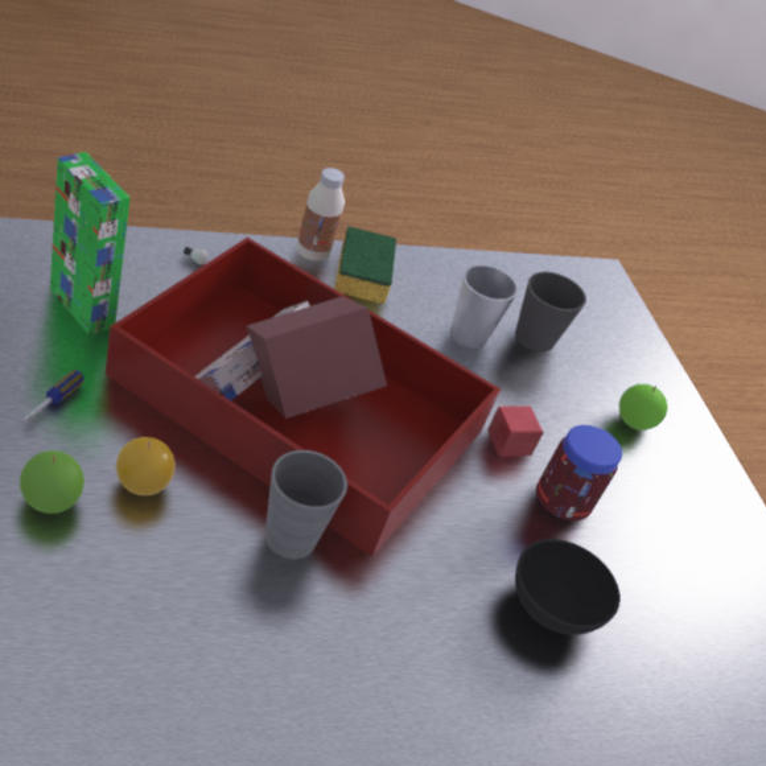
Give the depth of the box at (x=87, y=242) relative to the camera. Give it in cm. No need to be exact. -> 122 centimeters.
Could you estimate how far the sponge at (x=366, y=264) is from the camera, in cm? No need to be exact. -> 145 centimeters.
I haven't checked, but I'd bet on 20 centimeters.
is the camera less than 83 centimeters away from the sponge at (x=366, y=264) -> No.
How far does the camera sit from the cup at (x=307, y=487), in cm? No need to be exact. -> 112 centimeters.
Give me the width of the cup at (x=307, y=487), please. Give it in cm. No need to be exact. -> 7 centimeters.
